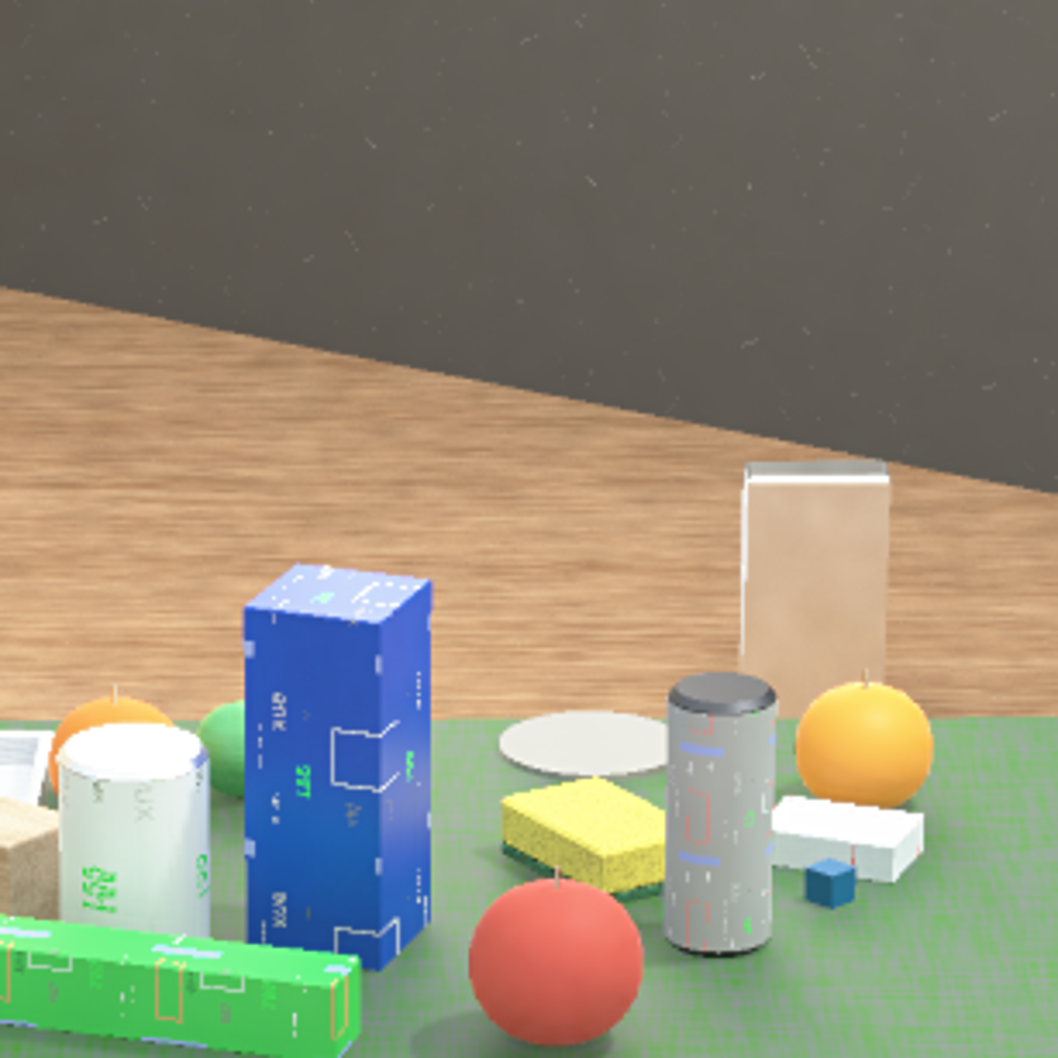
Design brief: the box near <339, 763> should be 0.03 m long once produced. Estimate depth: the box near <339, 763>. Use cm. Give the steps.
Real size ≈ 18.8 cm
Opposite edges: (337, 570), (337, 952)
Size in pixels = 952 - 570 = 382 px
Focal length ≈ 6560 px
Depth = focal length × real size / size in pixels = 6560 × 18.8 / 382 = 322.8 cm
